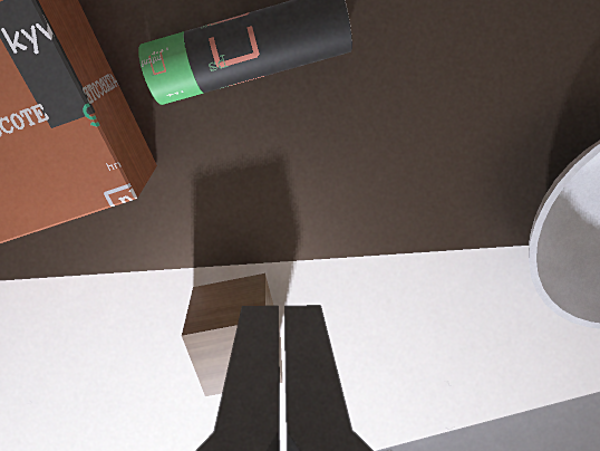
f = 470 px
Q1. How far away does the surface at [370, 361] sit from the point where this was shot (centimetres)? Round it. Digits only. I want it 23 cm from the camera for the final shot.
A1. 25

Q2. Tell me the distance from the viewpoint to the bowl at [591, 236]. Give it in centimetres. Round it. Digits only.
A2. 21

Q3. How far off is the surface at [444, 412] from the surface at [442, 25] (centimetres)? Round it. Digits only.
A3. 20

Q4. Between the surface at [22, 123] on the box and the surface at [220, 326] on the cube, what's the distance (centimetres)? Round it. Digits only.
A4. 10

